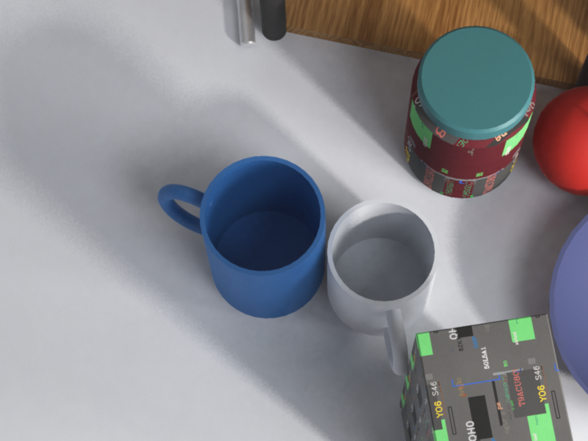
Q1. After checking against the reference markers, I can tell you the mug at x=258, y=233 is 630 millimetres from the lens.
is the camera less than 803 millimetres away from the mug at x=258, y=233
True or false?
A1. true

